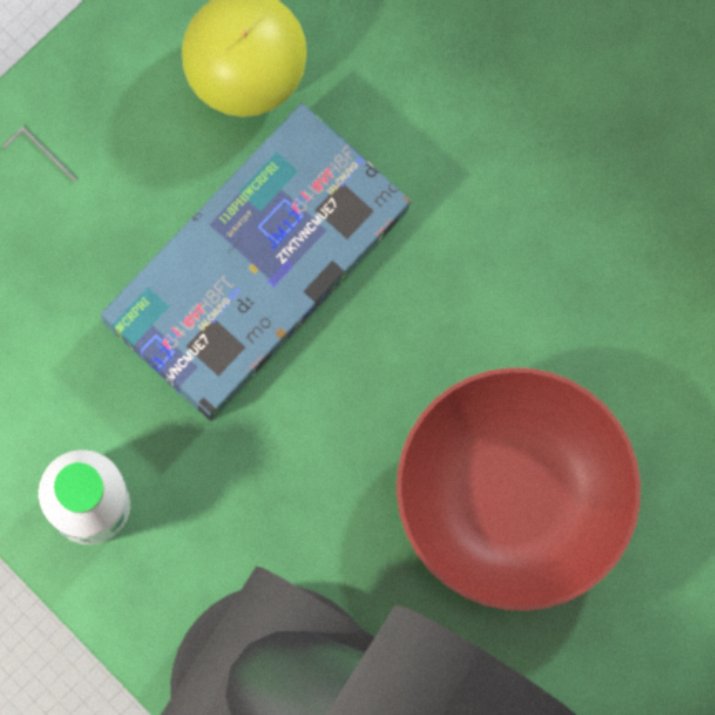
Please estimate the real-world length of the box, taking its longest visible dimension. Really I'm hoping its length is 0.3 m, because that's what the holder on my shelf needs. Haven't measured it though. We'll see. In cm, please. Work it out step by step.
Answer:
Distance: about 137.6 cm
Endpoints: (154, 368), (356, 153)
Apparent size = sqrt((356 - 154)^2 + (368 - 153)^2) = 295 px
Focal length: about 2130 px
Physical size = distance * apparent size / focal length = 137.6 * 295 / 2130 = 19.1 cm
